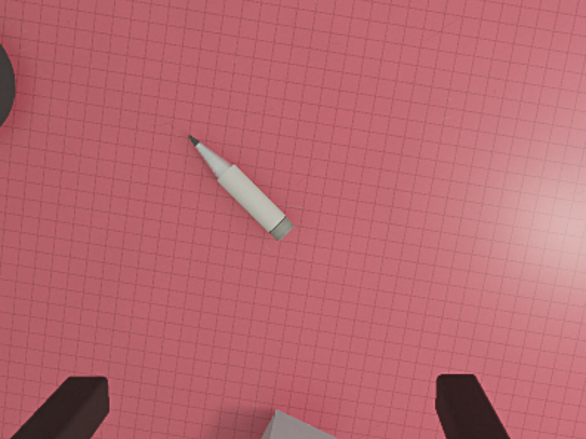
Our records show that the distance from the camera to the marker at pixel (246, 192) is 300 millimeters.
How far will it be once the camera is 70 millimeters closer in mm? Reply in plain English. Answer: That comes to 230 millimeters.
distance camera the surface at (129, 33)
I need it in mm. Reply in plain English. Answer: The distance from the camera to the surface at (129, 33) is 302 millimeters.
